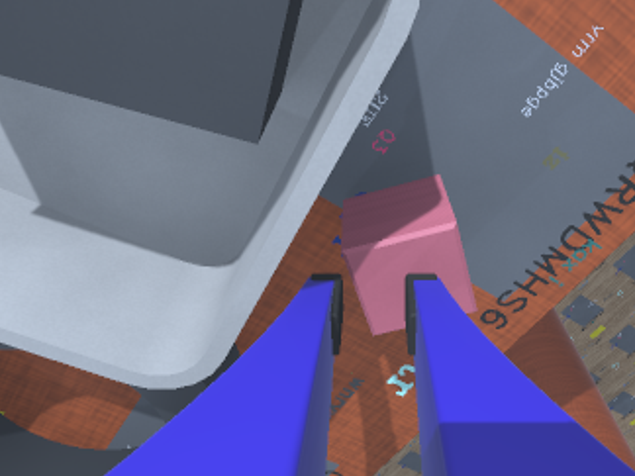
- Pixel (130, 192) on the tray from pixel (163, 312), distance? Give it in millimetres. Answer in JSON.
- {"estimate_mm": 35}
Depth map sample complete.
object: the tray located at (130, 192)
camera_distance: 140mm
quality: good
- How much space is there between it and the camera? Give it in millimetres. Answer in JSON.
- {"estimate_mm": 140}
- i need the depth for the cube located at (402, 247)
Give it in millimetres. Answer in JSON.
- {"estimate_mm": 115}
